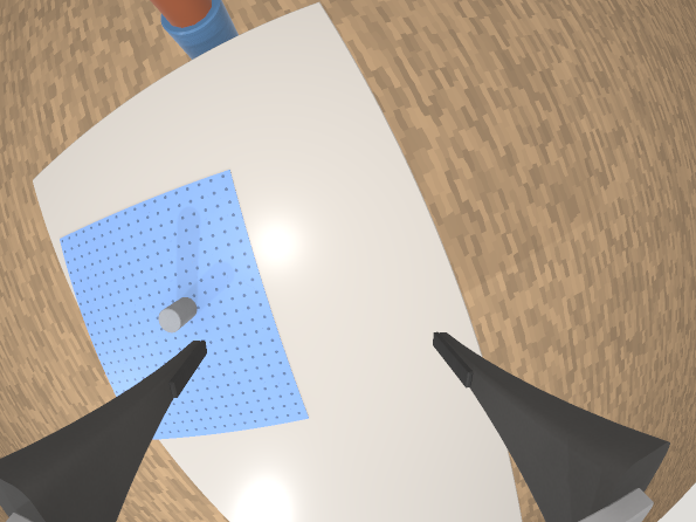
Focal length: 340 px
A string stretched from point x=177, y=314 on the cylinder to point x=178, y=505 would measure 1592 millimetres.
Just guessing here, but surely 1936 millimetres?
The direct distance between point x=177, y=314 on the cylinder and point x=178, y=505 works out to 1592 millimetres.
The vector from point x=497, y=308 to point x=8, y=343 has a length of 2290 millimetres.
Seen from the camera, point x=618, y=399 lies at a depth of 1326 millimetres.
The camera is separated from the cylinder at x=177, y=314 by 352 millimetres.
